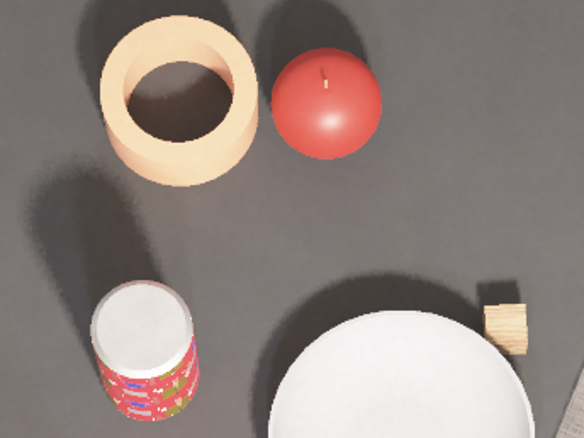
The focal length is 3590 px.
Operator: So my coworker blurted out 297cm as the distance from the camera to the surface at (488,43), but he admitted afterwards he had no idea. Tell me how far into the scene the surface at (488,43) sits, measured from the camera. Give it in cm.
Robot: 250
